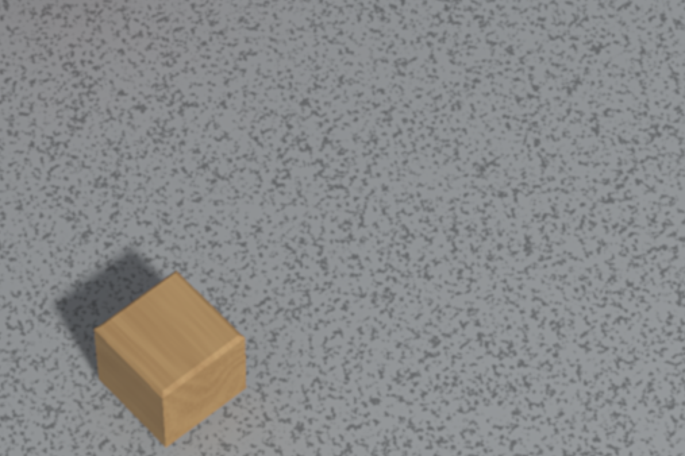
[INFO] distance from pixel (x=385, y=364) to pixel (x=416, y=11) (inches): 4.9
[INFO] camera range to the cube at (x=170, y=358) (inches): 32.8
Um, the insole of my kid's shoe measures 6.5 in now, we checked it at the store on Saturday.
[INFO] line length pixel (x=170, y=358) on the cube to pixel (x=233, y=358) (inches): 0.7
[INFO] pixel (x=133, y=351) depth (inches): 32.8
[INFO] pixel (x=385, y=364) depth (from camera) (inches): 34.1
